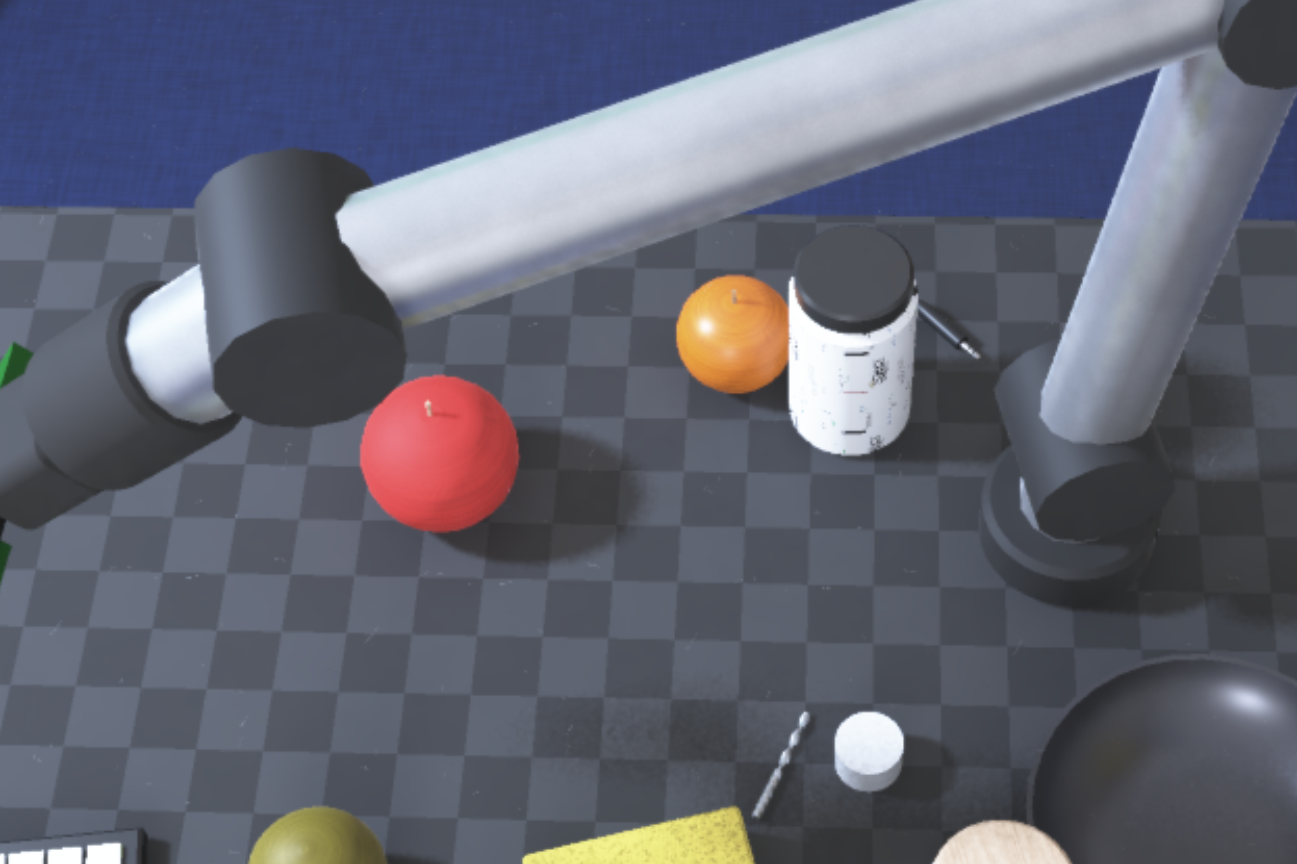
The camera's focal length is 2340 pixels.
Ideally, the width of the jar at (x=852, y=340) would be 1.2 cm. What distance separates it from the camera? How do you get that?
Real span ≈ 6.2 cm
Edges: (790, 340), (912, 340)
Span in the image = 912 − 790 = 122 px
Depth = focal length × real span ÷ span in the image = 2340 × 6.2 ÷ 122 = 118.9 cm
